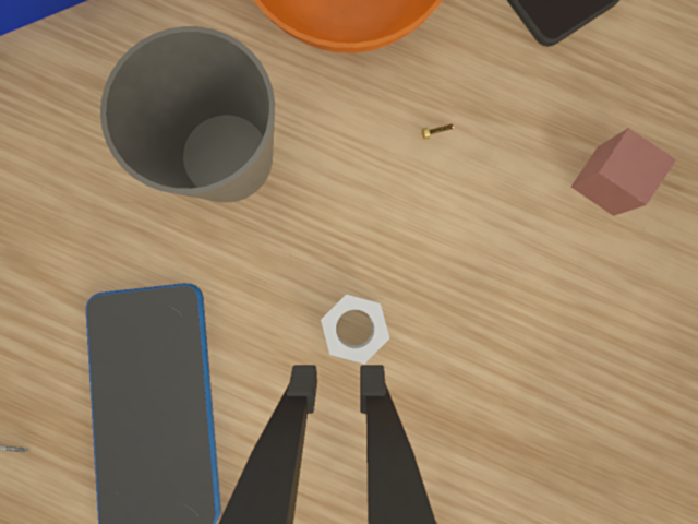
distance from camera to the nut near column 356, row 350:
11.1 in
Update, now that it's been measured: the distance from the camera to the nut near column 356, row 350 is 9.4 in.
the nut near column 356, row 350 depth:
9.4 in
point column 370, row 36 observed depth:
10.5 in
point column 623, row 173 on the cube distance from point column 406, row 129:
4.7 in
